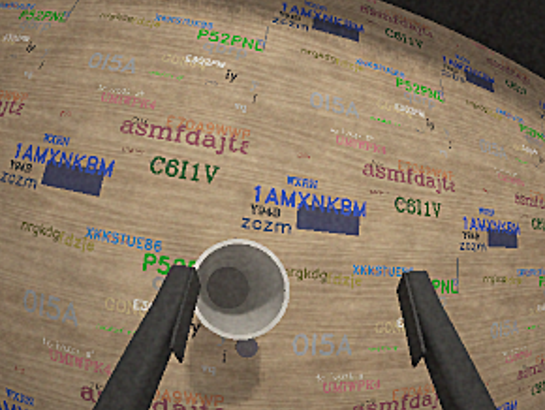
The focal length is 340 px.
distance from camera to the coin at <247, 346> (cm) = 30
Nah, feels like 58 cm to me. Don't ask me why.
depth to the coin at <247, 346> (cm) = 30
